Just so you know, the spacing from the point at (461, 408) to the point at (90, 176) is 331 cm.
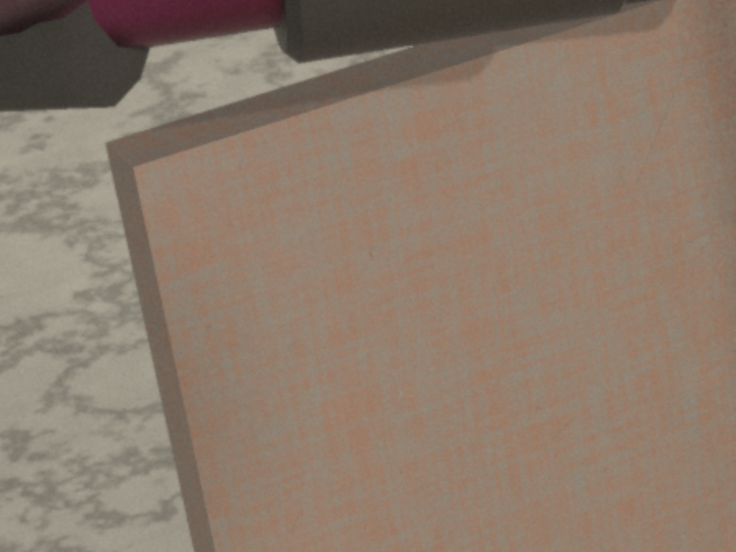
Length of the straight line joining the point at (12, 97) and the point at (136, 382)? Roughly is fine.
I get 282 cm.
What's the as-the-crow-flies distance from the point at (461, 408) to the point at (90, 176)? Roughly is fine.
Straight line: 331 cm.
